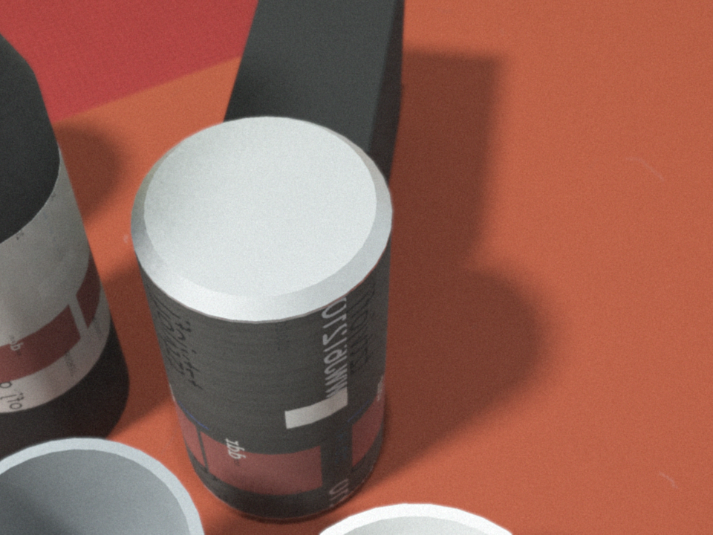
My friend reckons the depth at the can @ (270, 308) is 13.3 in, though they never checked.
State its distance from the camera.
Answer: 10.3 in
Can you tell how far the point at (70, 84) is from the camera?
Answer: 70.4 in
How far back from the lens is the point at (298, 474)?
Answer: 13 in
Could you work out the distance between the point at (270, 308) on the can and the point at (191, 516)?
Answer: 2.1 in
